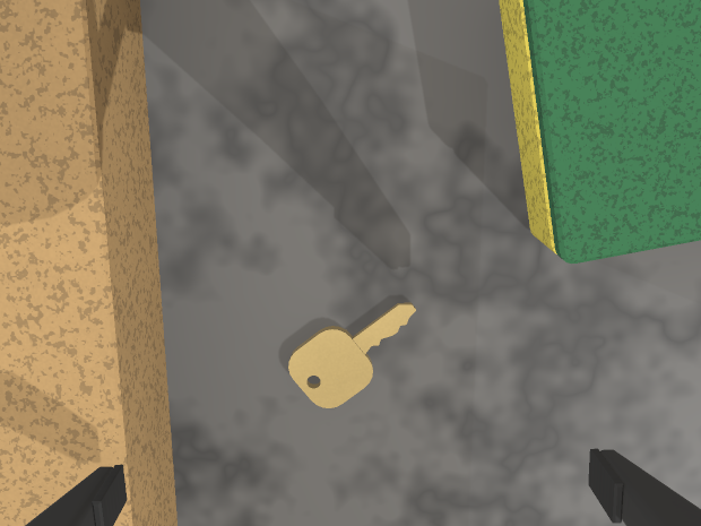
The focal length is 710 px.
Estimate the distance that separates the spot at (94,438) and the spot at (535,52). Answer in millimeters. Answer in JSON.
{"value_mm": 132}
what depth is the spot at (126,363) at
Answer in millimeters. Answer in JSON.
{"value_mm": 167}
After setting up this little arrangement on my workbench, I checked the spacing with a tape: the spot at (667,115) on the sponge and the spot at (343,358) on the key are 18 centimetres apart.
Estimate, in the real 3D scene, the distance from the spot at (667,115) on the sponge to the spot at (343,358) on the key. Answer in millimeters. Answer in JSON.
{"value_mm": 180}
